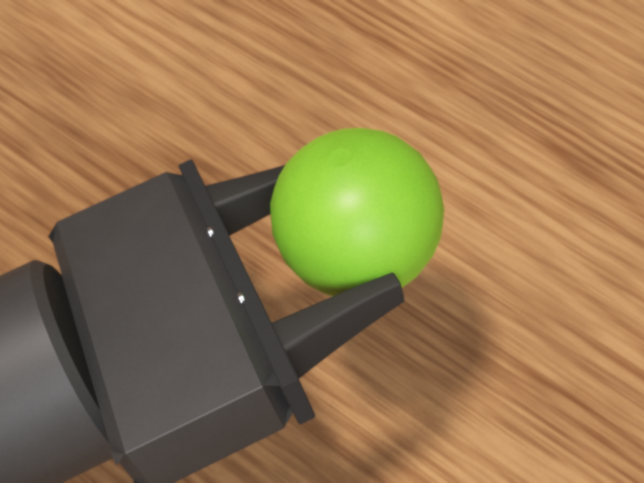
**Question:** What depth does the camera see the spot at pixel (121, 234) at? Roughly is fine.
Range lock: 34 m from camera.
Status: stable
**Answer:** That 34 m doesn't fit this picture. I'd estimate 34 cm.

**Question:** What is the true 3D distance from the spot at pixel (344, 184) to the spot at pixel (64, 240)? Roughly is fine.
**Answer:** 11 cm

